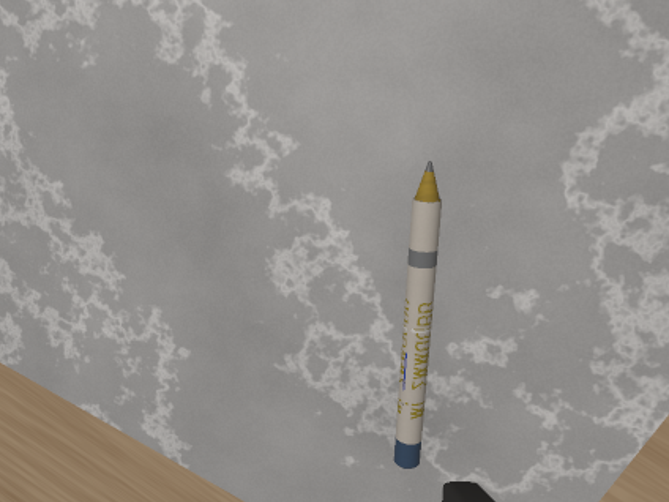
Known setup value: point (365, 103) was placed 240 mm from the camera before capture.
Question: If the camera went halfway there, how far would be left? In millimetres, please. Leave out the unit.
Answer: 120

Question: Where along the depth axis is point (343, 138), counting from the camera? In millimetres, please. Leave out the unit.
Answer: 245

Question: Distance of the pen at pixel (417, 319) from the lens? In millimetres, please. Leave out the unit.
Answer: 248

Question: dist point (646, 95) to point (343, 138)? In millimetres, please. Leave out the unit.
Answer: 100

